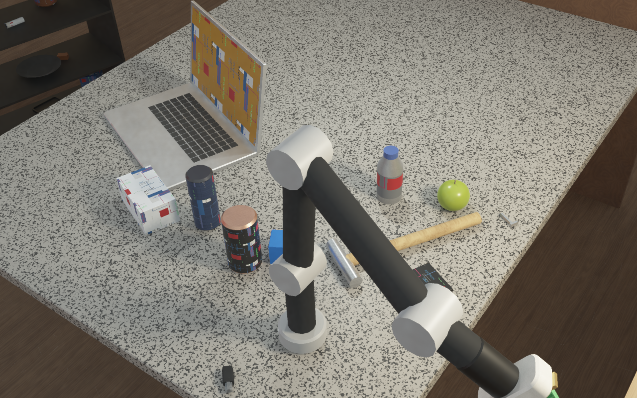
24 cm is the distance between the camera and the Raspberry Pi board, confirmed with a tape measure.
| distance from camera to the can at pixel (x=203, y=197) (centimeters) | 140.9 |
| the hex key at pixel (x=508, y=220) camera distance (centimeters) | 145.8 |
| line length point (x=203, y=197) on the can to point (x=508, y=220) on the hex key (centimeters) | 60.4 |
